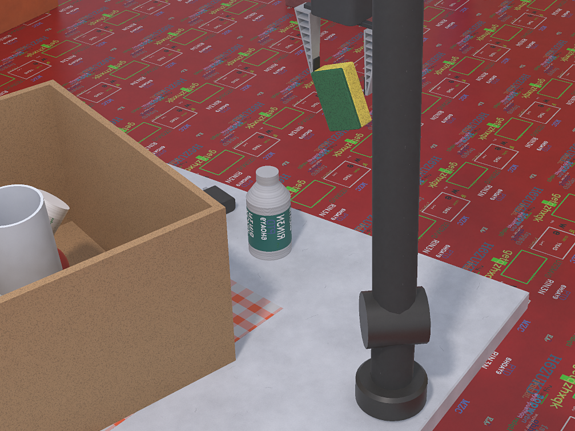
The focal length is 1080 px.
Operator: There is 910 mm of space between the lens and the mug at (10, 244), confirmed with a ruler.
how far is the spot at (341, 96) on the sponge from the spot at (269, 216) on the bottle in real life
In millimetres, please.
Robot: I get 153 mm.
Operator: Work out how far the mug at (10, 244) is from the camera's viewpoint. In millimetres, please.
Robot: Based on your figure, 910 mm.
